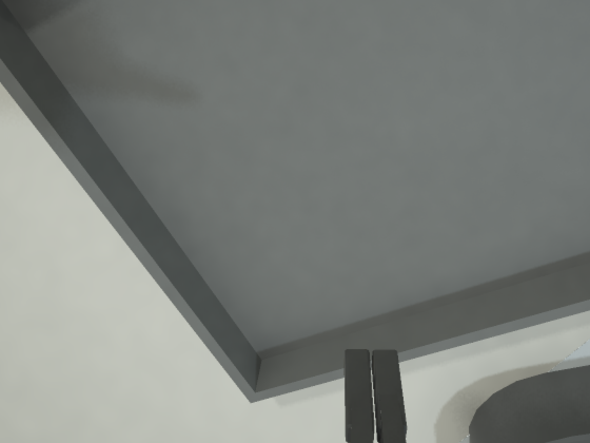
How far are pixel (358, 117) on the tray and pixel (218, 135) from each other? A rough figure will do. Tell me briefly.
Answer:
About 7 centimetres, straight-line.
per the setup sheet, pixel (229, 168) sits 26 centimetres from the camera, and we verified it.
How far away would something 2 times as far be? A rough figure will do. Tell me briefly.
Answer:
That would be 52 centimetres.
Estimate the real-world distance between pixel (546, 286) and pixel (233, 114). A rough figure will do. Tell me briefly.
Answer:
I get 18 centimetres.
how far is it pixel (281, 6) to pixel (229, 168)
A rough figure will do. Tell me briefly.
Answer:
8 centimetres
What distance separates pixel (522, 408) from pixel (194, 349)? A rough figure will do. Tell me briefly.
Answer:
I get 20 centimetres.
